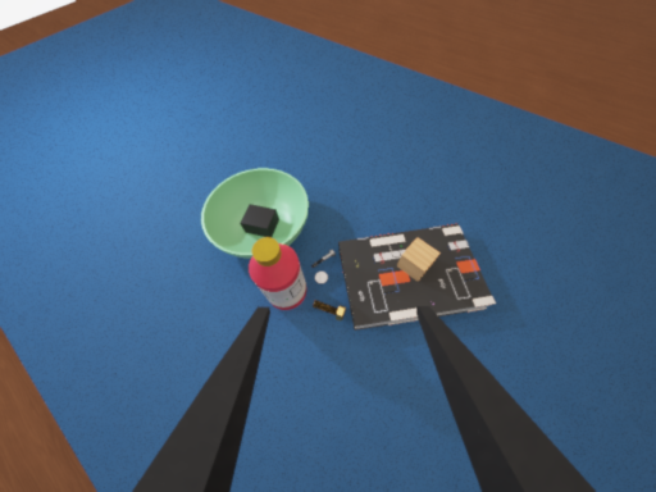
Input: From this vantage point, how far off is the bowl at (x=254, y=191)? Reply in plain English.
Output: The camera sees the bowl at (x=254, y=191) at a depth of 0.475 metres.
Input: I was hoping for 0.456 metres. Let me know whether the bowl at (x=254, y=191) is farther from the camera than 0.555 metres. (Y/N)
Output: N
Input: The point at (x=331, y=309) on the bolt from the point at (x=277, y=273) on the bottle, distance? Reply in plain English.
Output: Between the point at (x=331, y=309) on the bolt and the point at (x=277, y=273) on the bottle, the distance is 0.111 metres.
